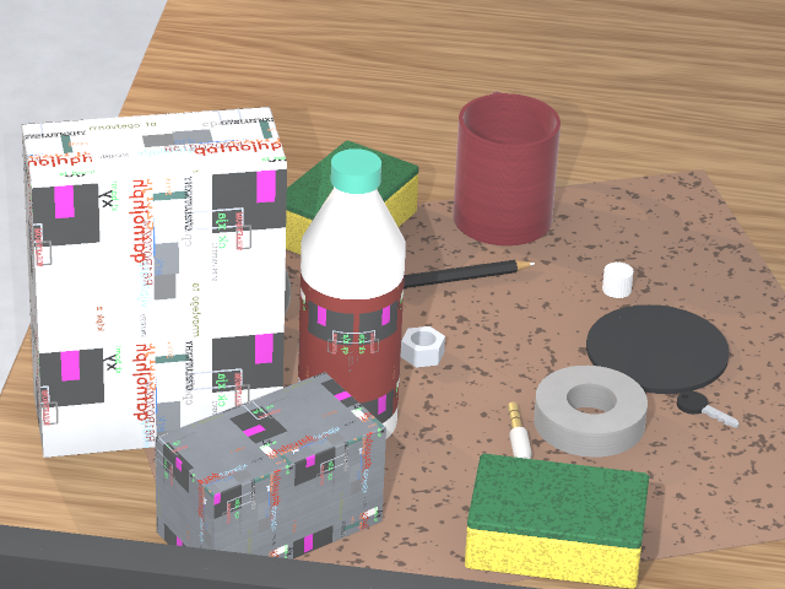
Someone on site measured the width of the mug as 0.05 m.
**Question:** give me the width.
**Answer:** 0.05 m

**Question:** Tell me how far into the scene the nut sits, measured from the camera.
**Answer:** 1.31 m

